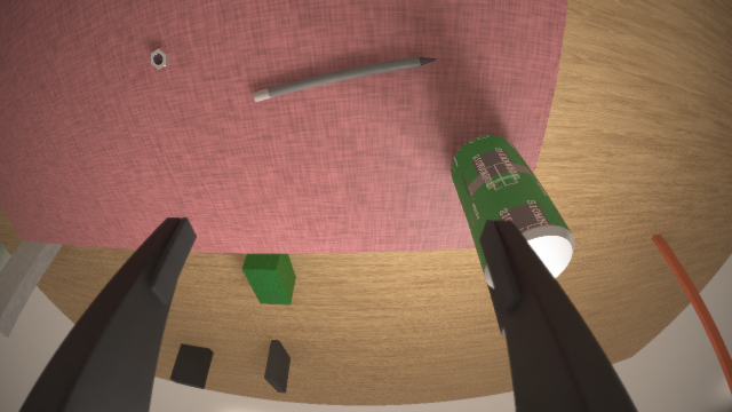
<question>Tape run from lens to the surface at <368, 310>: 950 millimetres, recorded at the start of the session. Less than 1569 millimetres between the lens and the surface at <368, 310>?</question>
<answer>Yes.</answer>
